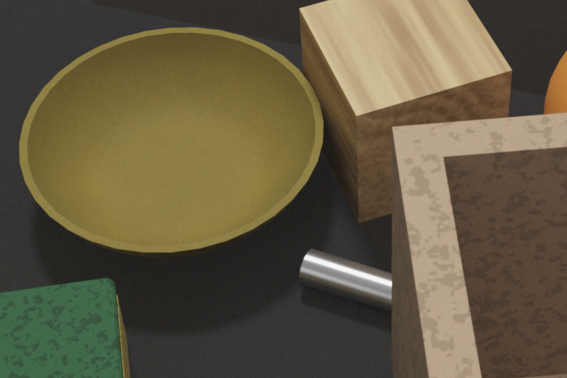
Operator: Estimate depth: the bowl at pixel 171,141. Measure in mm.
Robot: 605 millimetres
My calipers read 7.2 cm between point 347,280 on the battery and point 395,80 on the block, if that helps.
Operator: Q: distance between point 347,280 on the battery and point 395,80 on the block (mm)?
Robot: 72 millimetres
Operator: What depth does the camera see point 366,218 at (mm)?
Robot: 574 millimetres
